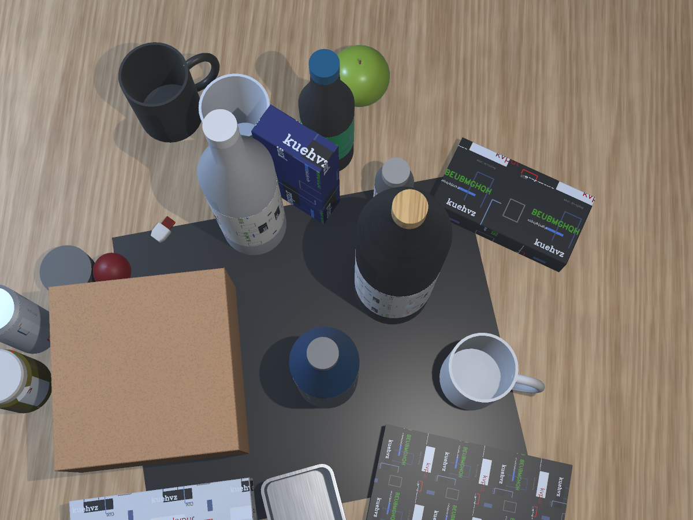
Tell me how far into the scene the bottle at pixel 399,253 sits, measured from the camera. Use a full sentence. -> Along the camera's viewing axis, the bottle at pixel 399,253 is 0.792 meters out.
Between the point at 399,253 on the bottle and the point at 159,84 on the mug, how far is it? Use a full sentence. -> The point at 159,84 on the mug and the point at 399,253 on the bottle are 0.465 meters apart.
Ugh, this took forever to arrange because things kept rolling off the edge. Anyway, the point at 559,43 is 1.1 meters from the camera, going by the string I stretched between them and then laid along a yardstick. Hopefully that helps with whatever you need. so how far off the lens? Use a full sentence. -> The distance between the lens and the point at 559,43 is 1.1 meters.
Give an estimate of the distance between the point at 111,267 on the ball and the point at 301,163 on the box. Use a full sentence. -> Between the point at 111,267 on the ball and the point at 301,163 on the box, the distance is 0.261 meters.
